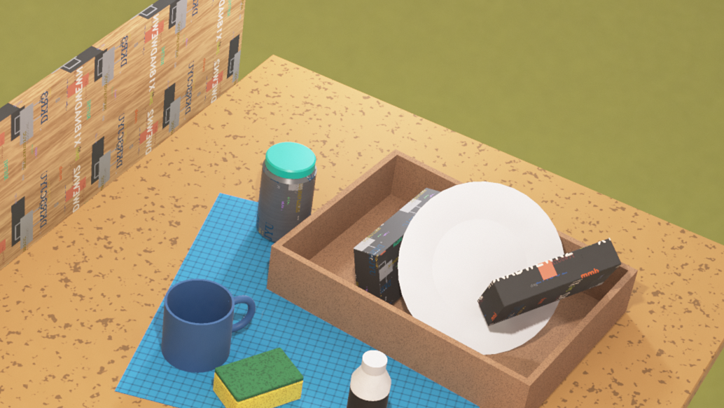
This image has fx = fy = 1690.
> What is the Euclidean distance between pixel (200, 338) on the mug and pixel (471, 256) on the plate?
39 cm
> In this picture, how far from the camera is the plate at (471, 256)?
225 cm
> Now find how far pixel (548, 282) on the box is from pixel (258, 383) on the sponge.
39 cm
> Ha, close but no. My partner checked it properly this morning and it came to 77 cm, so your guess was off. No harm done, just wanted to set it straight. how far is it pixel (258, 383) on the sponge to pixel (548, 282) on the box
77 cm
